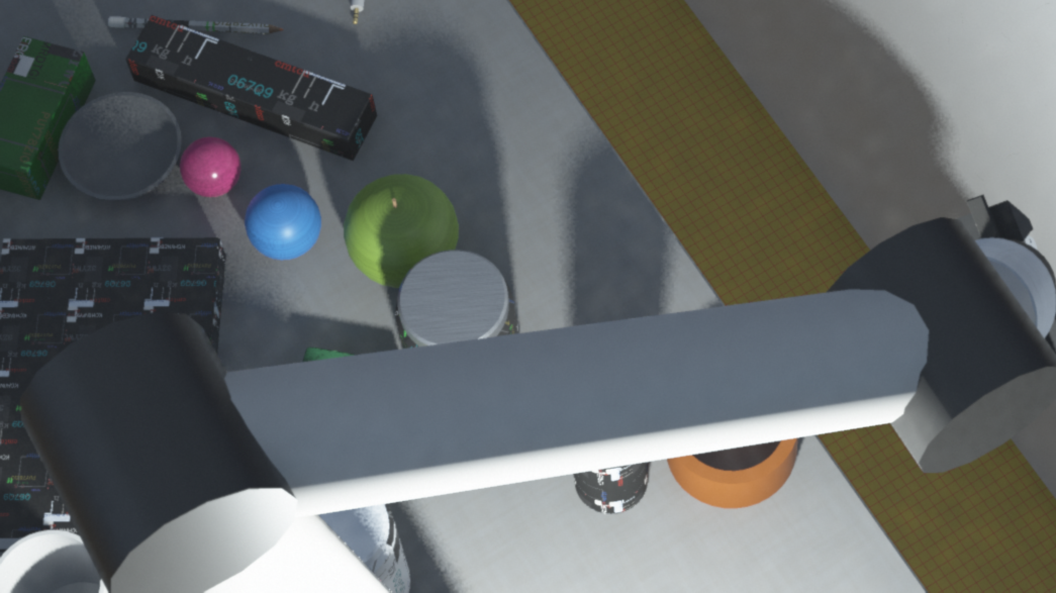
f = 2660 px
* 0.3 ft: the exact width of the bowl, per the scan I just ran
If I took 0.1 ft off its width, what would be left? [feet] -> 0.2 ft.
